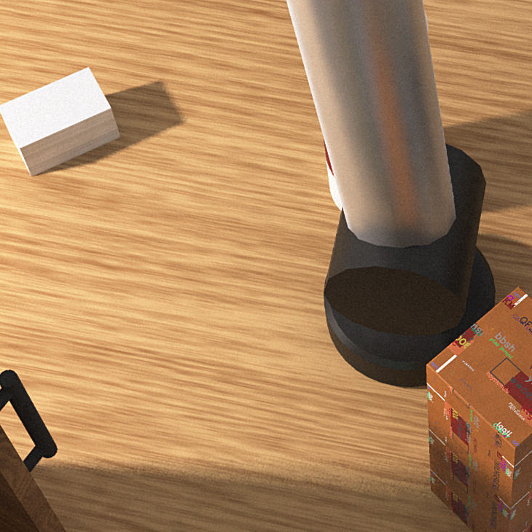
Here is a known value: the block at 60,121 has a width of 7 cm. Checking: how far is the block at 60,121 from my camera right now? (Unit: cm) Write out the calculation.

Actual size = 7.0 cm (as stated)
Opposite edges: (14, 141), (106, 100)
Size in the image = sqrt((106 - 14)^2 + (141 - 100)^2) = 101 px
Focal length: about 1580 px
Distance from the camera = focal length * actual size / size in the image = 1580 * 7.0 / 101 = 109.5 cm
